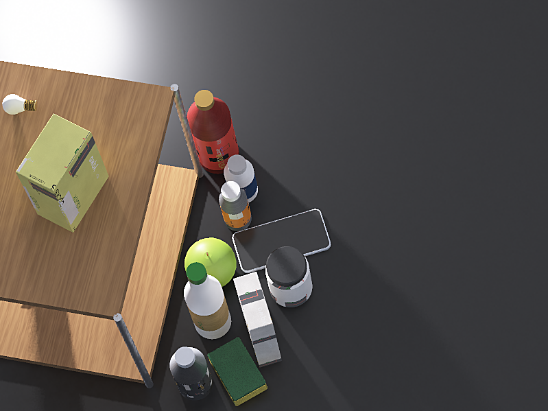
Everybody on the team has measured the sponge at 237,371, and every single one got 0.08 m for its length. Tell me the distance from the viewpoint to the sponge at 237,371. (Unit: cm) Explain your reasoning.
True span ≈ 8.0 cm (given)
Endpoints: (222, 346), (252, 396)
Apparent span = √((252 - 222)² + (396 - 346)²) = 58 px
Focal length ≈ 1920 px
Depth = focal length × true span / apparent span = 1920 × 8.0 / 58 = 264.8 cm
